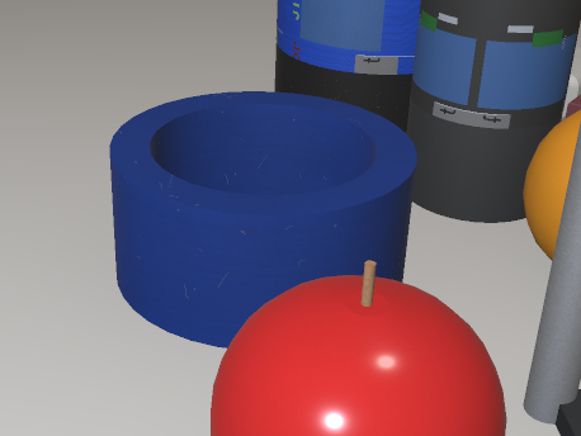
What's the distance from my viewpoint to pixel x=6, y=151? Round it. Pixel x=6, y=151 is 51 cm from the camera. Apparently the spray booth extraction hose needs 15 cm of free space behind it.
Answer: 51 cm.
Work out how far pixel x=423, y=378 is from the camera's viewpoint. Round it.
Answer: 24 cm.
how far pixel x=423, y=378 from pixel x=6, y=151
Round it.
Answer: 34 cm.
